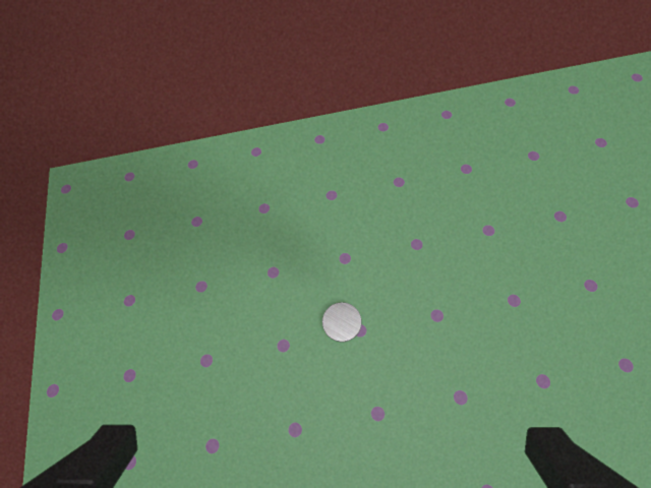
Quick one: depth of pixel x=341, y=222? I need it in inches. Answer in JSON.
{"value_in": 8.8}
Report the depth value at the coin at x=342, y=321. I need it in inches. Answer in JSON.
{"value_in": 7.9}
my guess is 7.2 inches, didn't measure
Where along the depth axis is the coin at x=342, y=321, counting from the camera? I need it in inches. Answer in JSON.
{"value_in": 7.9}
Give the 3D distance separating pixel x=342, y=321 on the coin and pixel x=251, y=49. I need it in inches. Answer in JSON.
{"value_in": 7.4}
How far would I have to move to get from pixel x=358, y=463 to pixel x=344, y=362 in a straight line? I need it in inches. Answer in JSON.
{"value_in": 1.7}
